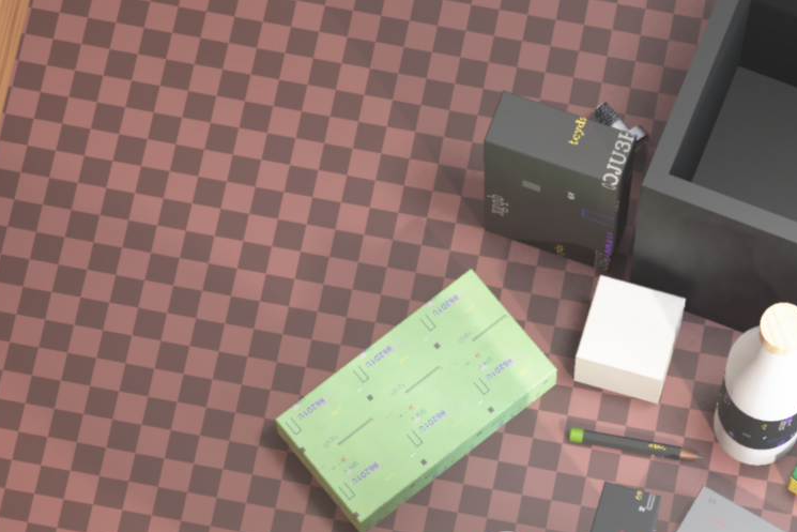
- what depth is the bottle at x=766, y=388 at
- 2.15 meters
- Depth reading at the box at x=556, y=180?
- 2.19 meters
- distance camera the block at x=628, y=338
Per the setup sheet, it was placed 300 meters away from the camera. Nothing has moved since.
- That 300 meters doesn't fit this picture. I'd estimate 2.26 meters.
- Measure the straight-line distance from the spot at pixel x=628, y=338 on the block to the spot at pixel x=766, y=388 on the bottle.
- 0.15 meters
